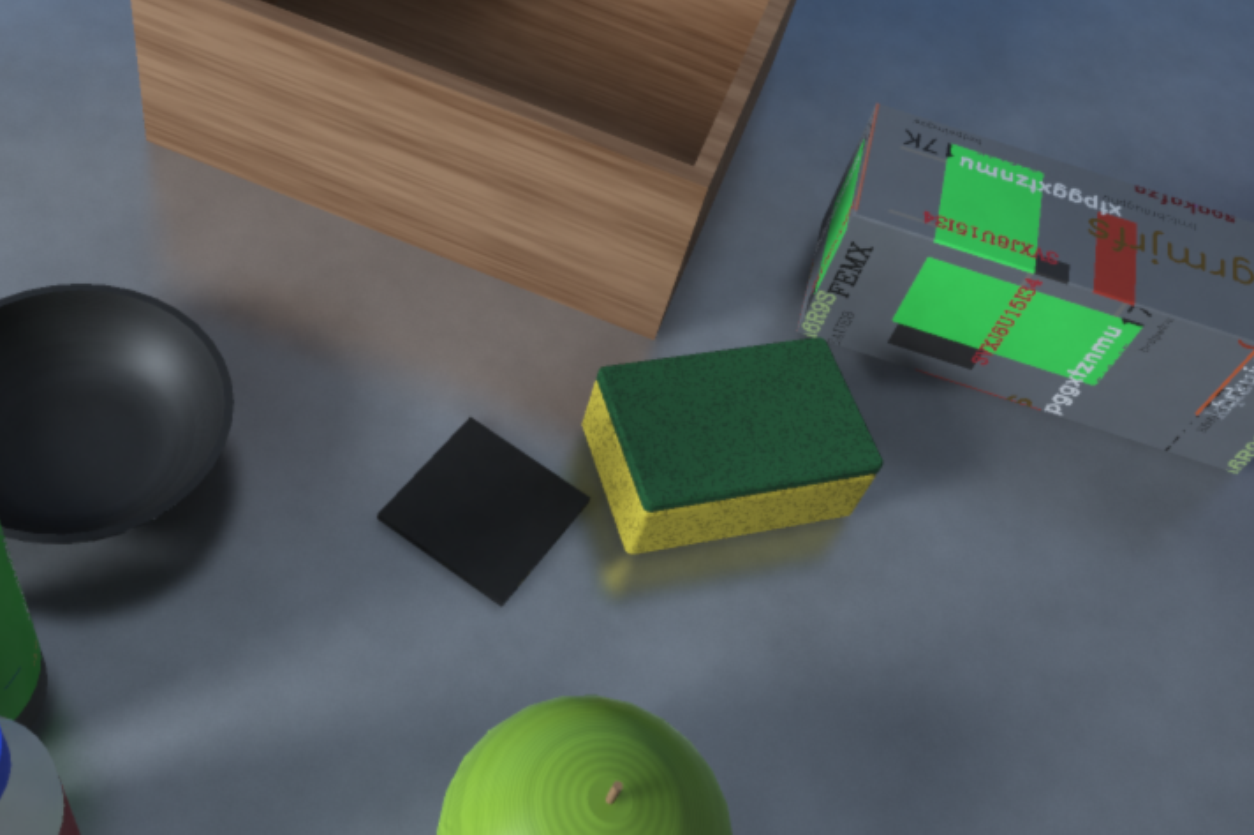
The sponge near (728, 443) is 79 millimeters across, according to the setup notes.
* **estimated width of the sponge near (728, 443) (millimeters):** 79
